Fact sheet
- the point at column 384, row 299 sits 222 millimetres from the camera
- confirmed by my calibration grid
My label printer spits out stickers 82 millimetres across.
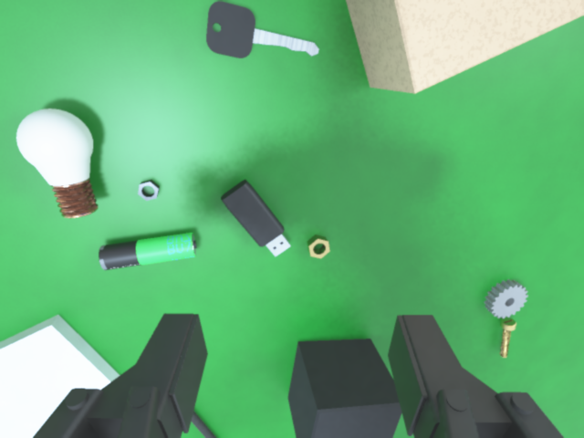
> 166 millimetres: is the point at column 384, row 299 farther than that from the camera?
yes
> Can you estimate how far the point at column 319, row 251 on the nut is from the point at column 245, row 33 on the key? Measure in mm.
115 millimetres
